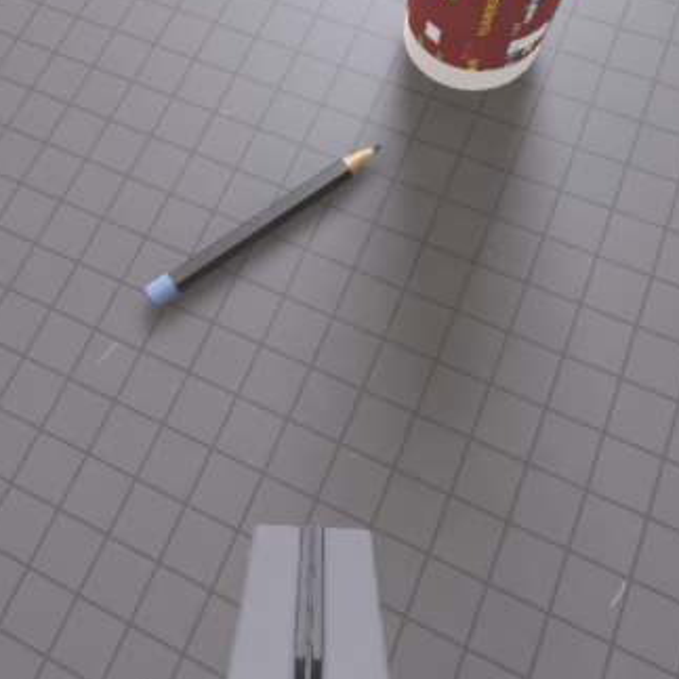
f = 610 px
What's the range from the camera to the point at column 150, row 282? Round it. 26 cm.
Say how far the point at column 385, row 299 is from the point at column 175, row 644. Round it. 15 cm.
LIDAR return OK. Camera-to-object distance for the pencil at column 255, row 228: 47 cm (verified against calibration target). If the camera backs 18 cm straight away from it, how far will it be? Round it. 65 cm.
